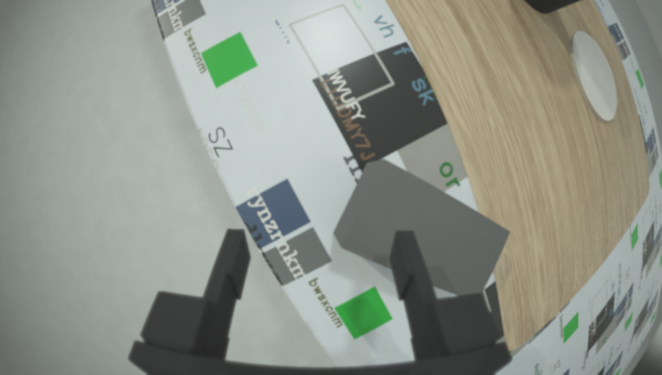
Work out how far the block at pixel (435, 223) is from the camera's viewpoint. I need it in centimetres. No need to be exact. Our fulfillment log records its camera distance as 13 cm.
13 cm
